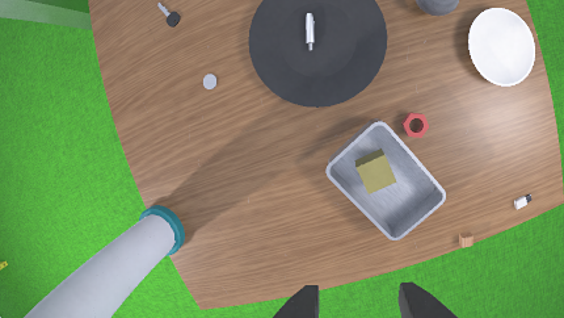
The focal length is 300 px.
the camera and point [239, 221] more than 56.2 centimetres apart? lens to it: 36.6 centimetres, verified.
No
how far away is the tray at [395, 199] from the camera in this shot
31.9 centimetres
